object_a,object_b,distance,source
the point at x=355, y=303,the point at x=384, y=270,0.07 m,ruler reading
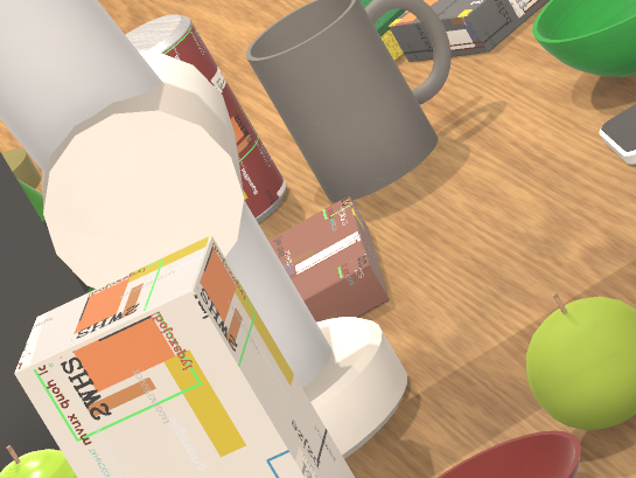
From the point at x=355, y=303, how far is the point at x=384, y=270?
0.07 m
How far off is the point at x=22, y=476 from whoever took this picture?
Roughly 3.61 m
